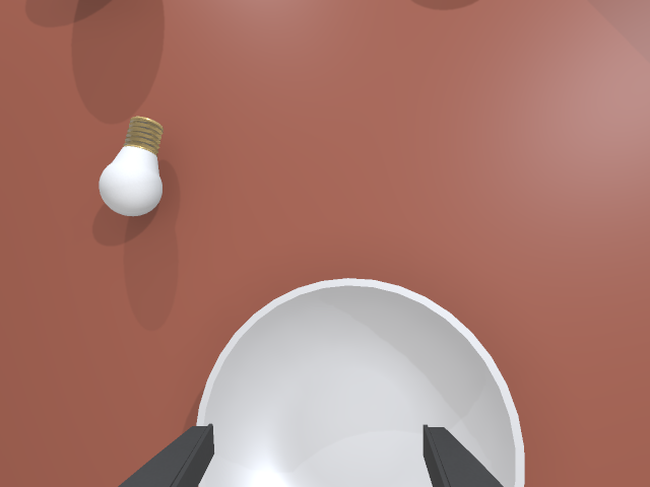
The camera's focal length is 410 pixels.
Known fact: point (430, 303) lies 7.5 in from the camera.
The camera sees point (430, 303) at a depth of 7.5 in.
